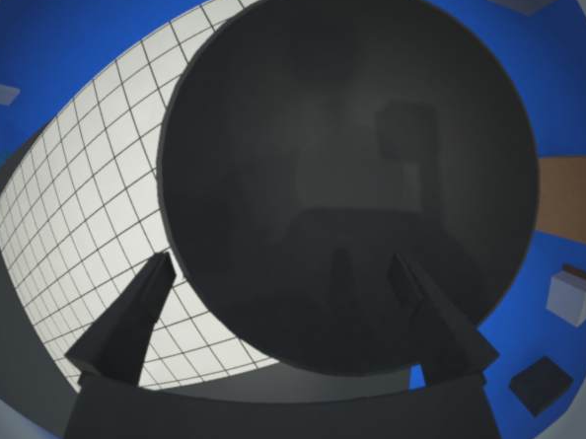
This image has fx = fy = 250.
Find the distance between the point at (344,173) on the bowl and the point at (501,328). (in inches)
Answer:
76.3 inches
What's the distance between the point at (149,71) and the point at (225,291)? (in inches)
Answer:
7.4 inches
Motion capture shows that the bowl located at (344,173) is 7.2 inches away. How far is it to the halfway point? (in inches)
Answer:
3.6 inches
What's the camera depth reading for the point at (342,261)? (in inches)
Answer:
7.2 inches
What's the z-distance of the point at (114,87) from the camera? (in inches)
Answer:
6.9 inches
